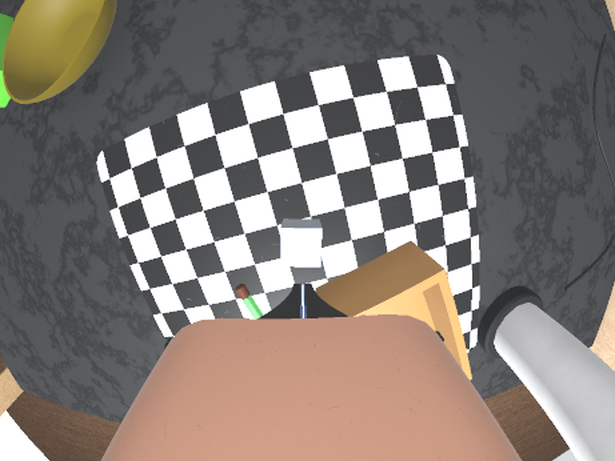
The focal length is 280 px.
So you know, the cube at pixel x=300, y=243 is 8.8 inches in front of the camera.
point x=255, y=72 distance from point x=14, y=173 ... 14.1 inches
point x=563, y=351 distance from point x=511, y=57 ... 12.1 inches
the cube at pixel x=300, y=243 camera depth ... 8.8 inches
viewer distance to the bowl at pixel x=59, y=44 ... 7.3 inches
